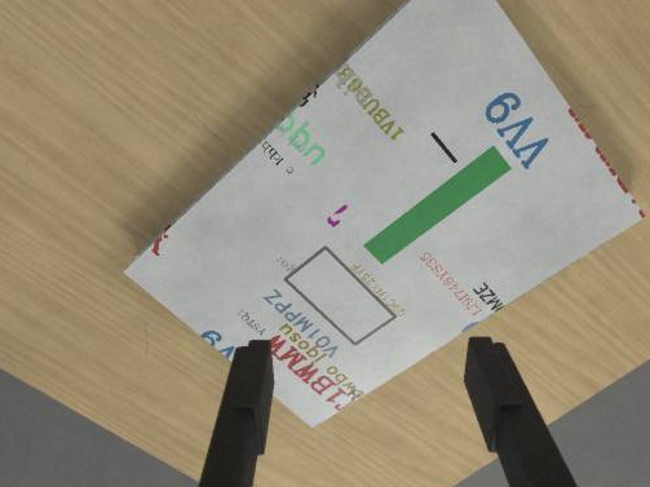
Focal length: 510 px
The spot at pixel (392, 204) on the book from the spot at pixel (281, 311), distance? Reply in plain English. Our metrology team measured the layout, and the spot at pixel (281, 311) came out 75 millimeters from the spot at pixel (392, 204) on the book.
A straight line from the spot at pixel (392, 204) on the book to the spot at pixel (281, 311) would be 75 millimeters long.

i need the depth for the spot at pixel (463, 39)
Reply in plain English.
The spot at pixel (463, 39) has a depth from the camera of 186 millimeters.

